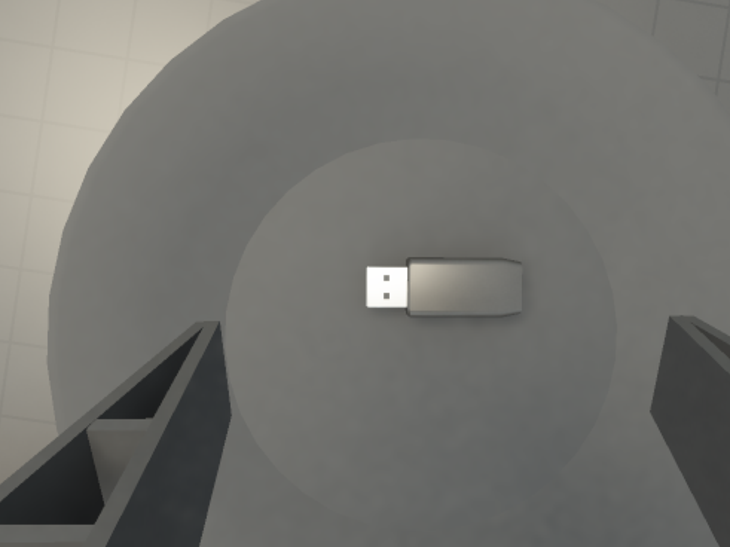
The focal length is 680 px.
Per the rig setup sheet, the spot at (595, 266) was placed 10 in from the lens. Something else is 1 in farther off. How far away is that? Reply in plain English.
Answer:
Going by the figure you gave, it's 11 in.
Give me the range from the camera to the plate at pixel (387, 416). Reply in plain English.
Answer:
9.9 in from the camera.
